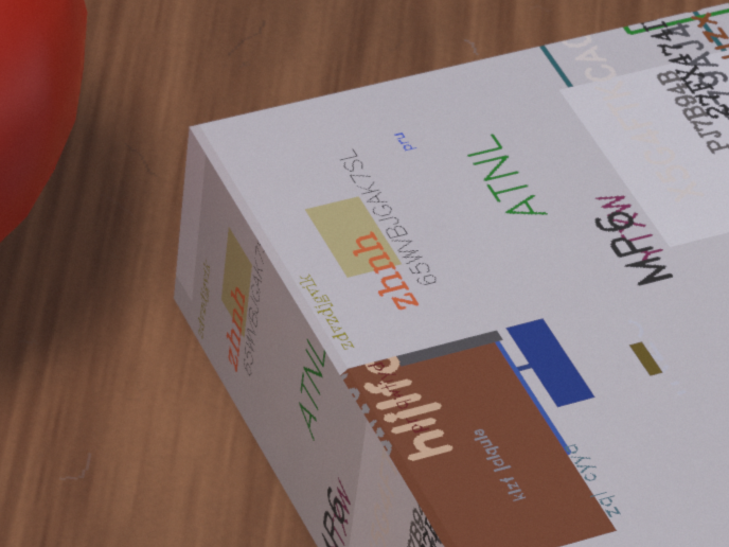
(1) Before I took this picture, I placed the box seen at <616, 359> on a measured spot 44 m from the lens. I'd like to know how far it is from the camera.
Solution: 44 m can't be right. It looks like about 43.9 cm.
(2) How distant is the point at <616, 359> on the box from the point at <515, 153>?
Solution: 3.4 cm.
